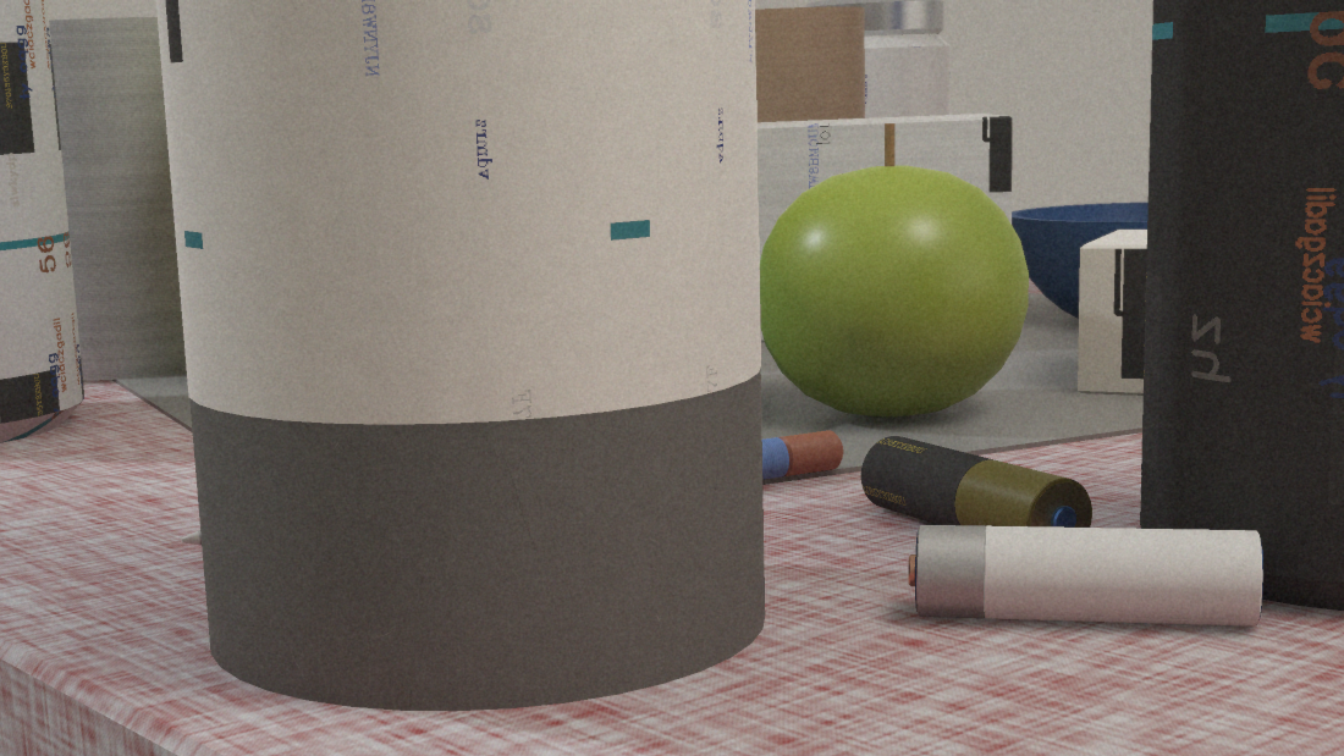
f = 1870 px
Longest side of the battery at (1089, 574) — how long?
5.1 centimeters

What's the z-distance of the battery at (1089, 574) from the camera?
27.8 centimeters

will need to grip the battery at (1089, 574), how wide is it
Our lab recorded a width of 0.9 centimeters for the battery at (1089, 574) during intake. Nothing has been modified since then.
0.9 centimeters

